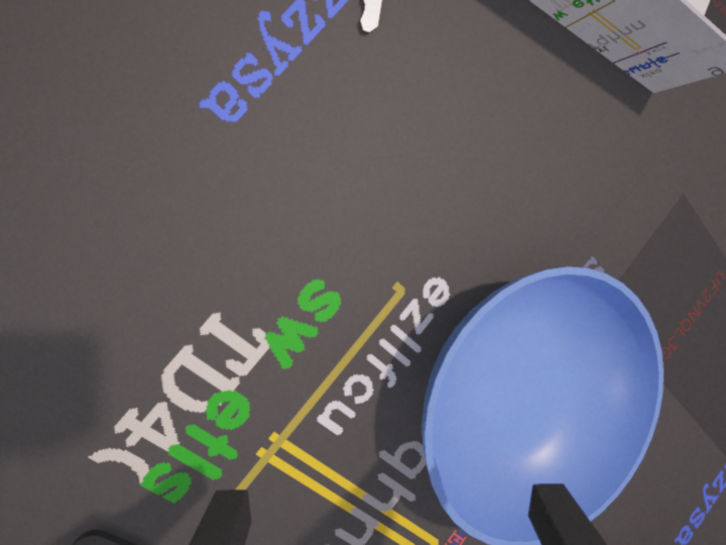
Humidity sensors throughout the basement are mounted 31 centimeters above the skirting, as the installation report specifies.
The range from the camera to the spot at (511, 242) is 20 centimeters.
